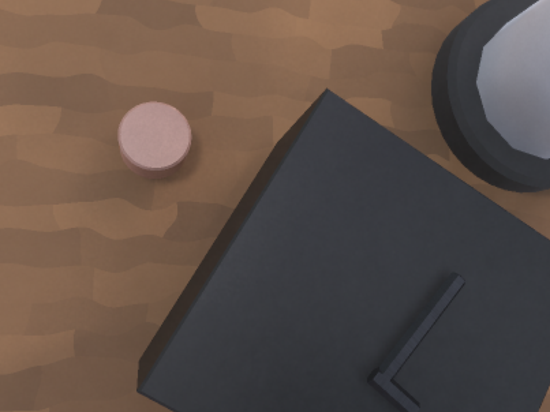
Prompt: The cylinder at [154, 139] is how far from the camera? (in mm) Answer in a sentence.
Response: Measured from the camera, the cylinder at [154, 139] is 247 mm away.

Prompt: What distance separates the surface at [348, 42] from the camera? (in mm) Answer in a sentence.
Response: The surface at [348, 42] has a depth from the camera of 288 mm.

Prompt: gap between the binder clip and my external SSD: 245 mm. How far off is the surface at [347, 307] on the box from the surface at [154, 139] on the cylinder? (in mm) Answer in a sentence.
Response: Measured point to point, the surface at [154, 139] on the cylinder and the surface at [347, 307] on the box are 100 mm apart.

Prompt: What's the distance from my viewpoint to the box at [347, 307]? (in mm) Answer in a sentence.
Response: The distance from the camera to the box at [347, 307] is 191 mm.

